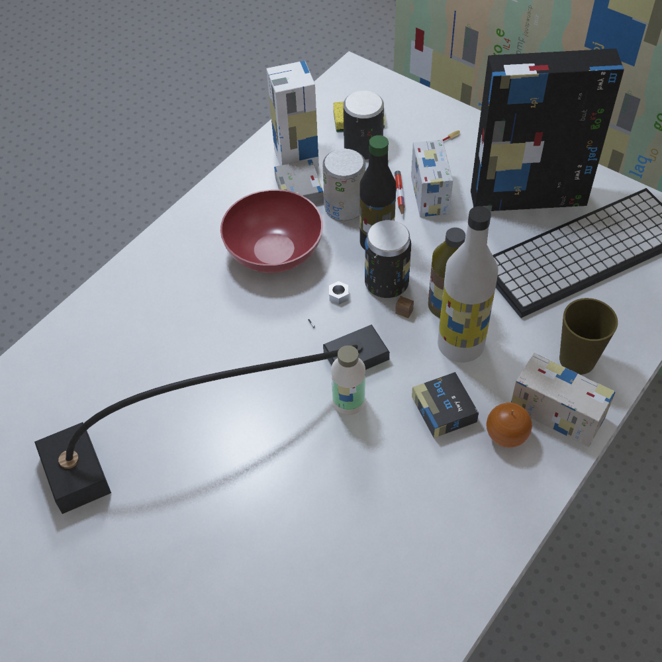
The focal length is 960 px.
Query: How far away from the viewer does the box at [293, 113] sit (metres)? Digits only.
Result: 1.67
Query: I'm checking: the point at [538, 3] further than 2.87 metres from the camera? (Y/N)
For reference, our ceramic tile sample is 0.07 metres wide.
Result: N
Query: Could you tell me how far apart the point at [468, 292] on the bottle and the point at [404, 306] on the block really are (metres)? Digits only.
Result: 0.19
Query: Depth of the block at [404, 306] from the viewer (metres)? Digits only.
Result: 1.55
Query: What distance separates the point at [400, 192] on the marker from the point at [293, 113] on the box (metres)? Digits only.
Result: 0.24
